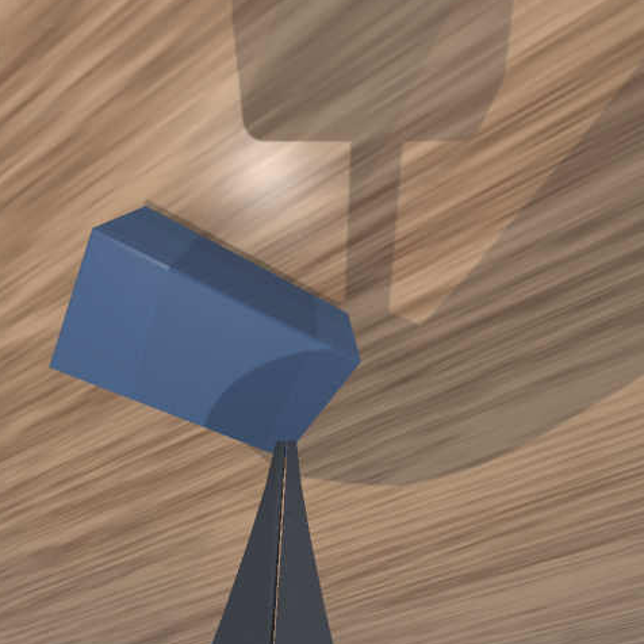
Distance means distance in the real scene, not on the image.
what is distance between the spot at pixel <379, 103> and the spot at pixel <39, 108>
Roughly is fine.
13 centimeters

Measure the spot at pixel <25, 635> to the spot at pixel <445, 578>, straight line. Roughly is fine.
38 centimeters

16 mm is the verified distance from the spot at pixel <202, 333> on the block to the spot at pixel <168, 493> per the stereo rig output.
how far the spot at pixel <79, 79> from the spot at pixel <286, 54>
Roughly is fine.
8 centimeters

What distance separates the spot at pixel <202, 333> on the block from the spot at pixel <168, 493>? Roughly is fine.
16 mm can't be right. It looks like about 16 centimeters.

